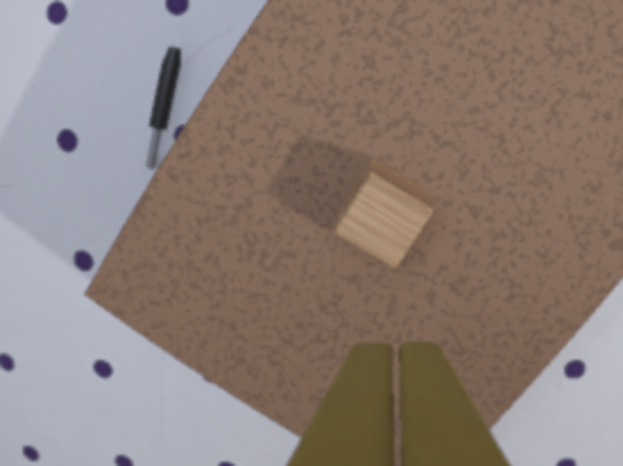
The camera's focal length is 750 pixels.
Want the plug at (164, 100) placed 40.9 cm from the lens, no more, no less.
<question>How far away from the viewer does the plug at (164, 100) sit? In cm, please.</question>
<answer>Approx. 29.5 cm.</answer>
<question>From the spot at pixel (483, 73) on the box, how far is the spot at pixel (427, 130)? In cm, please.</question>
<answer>Approx. 2.4 cm.</answer>
